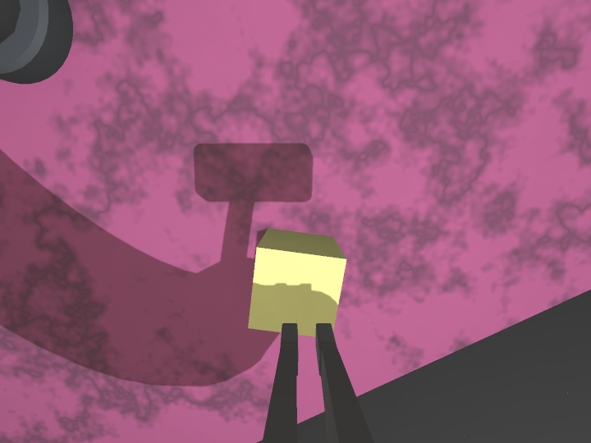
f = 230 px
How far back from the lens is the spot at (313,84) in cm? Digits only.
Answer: 17.4
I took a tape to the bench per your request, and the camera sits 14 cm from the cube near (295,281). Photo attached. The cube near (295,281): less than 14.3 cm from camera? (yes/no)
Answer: yes
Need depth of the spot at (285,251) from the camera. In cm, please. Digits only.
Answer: 13.7
